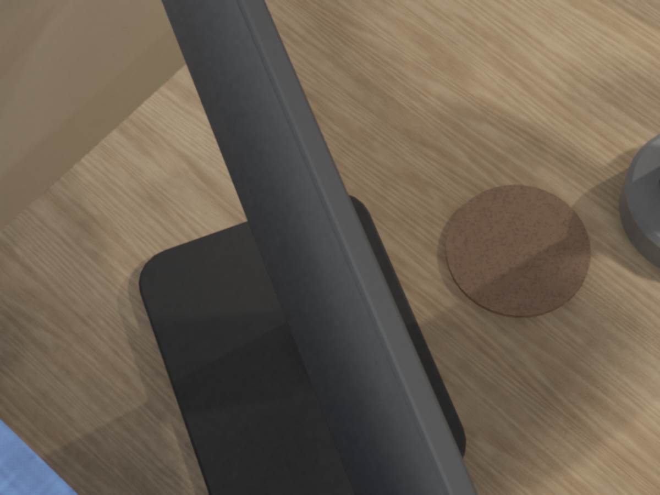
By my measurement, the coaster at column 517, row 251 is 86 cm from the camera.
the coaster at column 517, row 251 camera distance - 86 cm
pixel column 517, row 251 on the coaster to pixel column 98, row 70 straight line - 37 cm
